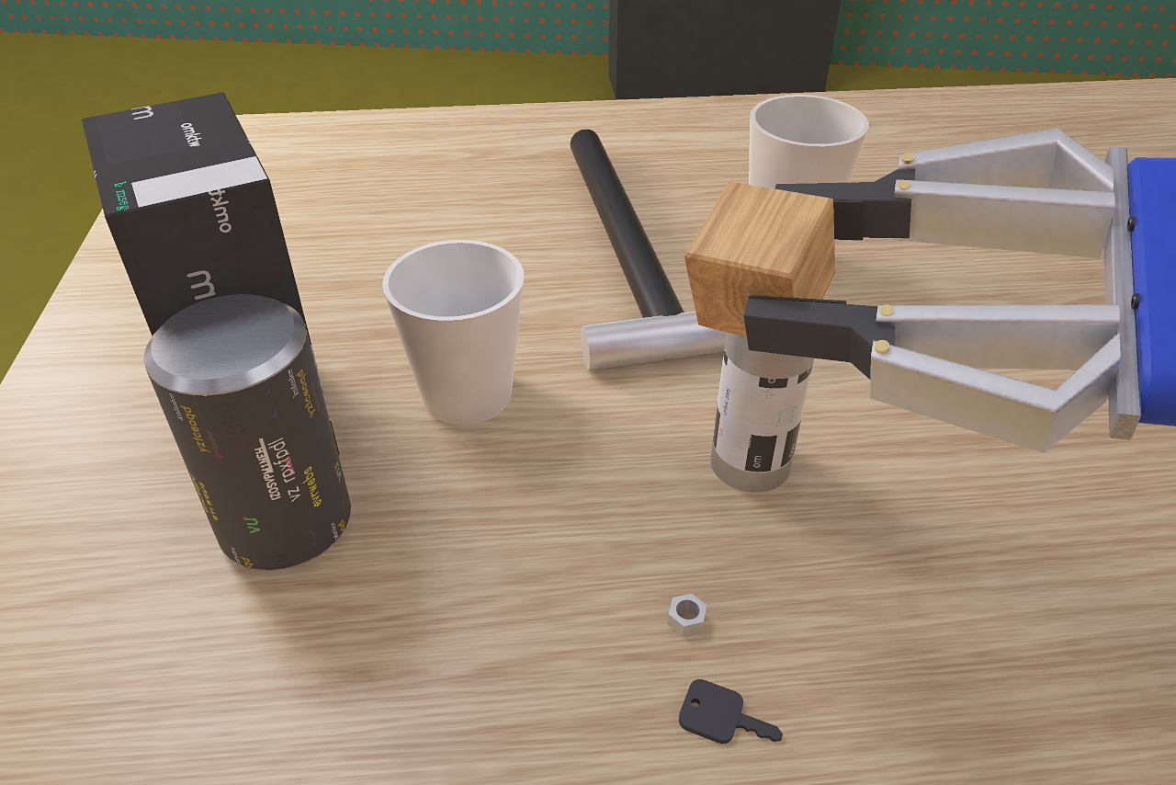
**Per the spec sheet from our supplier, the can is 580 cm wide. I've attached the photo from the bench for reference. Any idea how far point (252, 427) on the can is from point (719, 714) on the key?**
22.9 cm

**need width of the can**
That 580 cm doesn't fit this picture. I'd estimate 6.4 cm.

